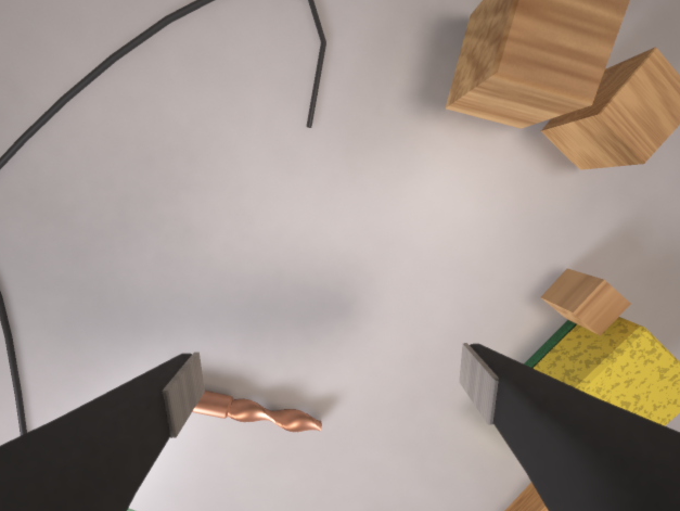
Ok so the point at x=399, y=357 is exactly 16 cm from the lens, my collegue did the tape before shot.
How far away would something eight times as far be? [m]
1.28 m.
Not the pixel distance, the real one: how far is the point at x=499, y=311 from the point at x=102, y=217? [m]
0.211 m.
